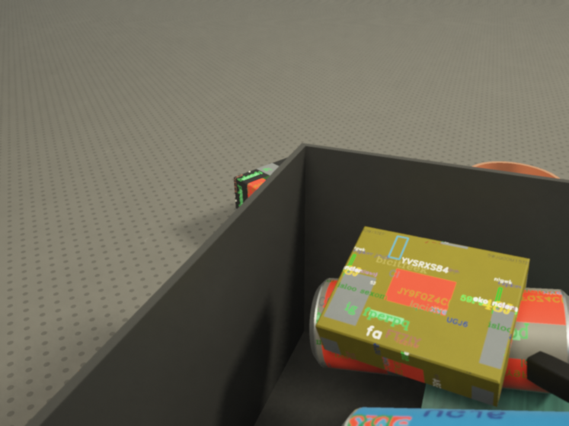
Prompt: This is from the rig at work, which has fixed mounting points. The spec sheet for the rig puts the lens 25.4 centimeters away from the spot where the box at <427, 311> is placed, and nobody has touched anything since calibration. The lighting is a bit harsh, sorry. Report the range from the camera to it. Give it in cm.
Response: 25.4 centimeters

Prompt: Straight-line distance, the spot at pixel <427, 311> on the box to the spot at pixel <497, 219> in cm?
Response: 10.2 centimeters

